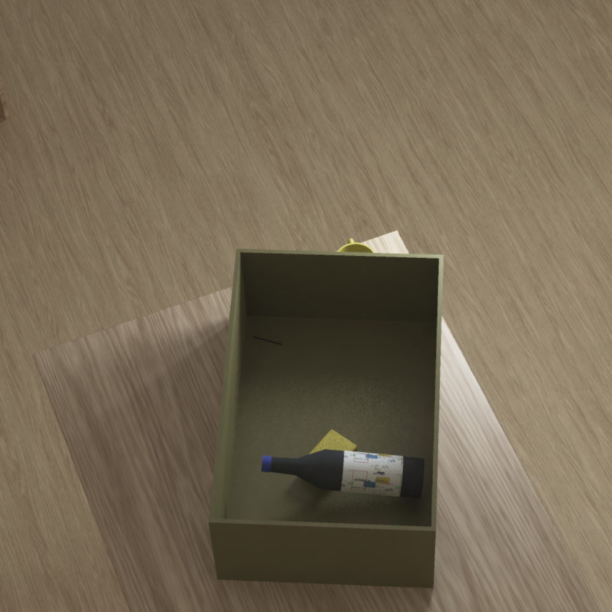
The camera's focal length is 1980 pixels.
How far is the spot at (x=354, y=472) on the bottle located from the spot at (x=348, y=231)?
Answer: 170 cm
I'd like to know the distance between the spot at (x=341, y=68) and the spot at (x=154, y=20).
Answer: 58 cm
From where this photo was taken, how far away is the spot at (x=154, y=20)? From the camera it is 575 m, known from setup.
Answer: 575 m can't be right. It looks like about 575 cm.
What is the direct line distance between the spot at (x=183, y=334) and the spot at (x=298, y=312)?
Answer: 23 cm
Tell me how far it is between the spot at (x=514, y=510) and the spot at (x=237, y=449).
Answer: 54 cm
